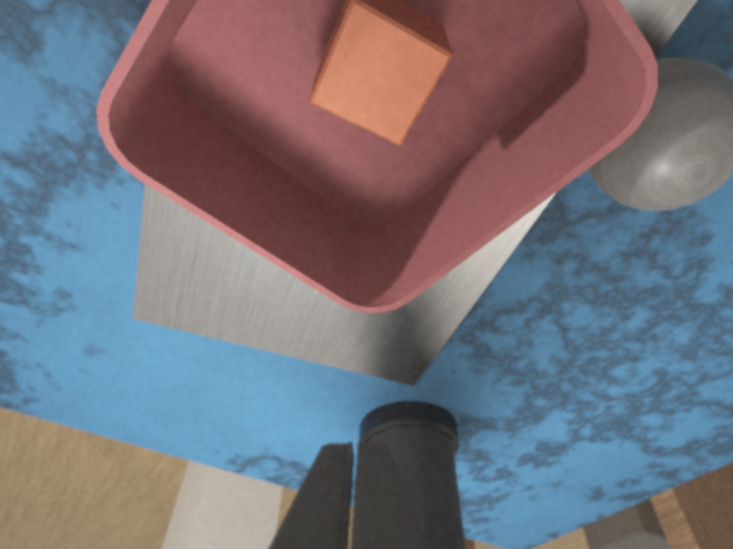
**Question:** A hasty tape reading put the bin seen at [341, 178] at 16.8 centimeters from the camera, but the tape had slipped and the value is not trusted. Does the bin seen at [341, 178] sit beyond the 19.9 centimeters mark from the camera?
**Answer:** yes

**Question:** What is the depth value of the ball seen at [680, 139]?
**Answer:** 19.1 centimeters

